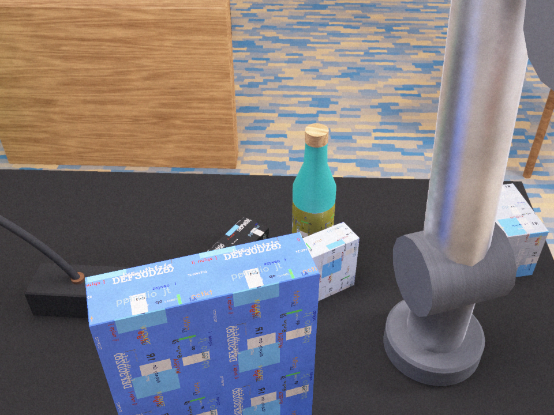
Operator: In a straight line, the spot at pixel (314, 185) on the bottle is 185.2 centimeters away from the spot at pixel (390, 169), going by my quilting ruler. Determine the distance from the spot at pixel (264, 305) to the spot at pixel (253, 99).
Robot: Roughly 276.7 centimeters
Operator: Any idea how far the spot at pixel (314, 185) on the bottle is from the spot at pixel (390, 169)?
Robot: 185.2 centimeters
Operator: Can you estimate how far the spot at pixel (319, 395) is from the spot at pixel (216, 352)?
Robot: Roughly 35.4 centimeters
